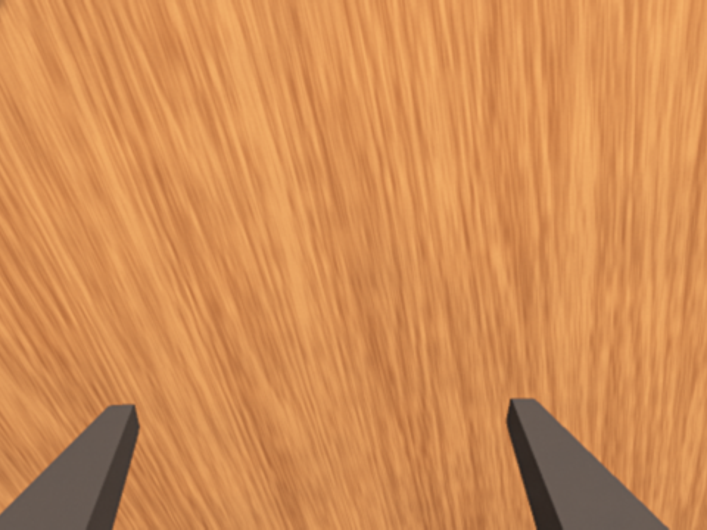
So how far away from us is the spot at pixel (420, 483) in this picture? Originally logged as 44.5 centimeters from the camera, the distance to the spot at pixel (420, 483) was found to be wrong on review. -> 32.1 centimeters
